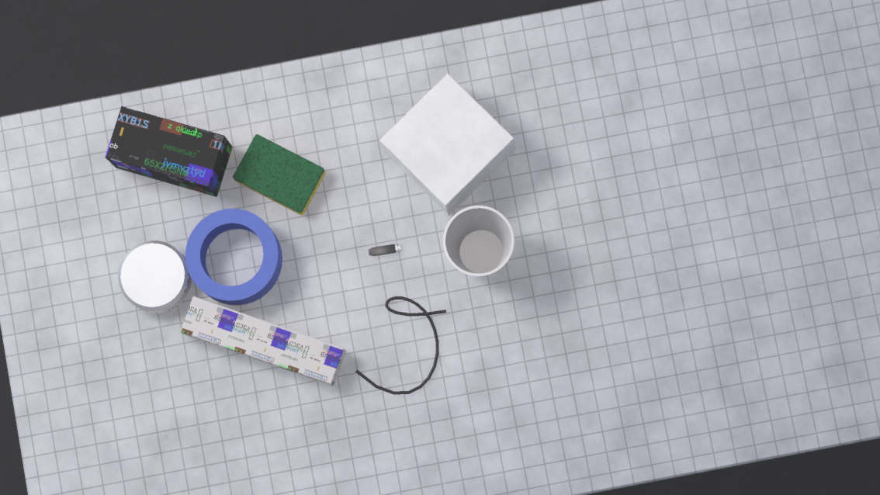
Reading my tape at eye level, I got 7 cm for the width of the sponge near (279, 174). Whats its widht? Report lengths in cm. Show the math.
Actual size ≈ 7.0 cm (from the question)
So the width is 7.0 cm.
